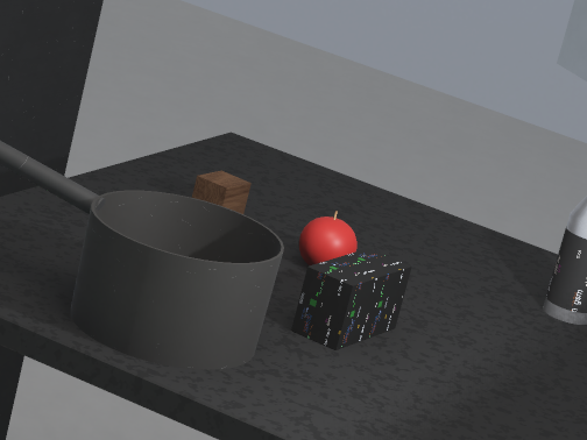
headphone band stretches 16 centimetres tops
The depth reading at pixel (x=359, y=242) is 286 centimetres.
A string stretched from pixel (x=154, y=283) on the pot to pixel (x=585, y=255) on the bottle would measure 65 centimetres.
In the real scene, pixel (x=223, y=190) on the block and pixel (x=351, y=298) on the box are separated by 38 centimetres, point to point.
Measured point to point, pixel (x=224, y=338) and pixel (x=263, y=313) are 6 centimetres apart.
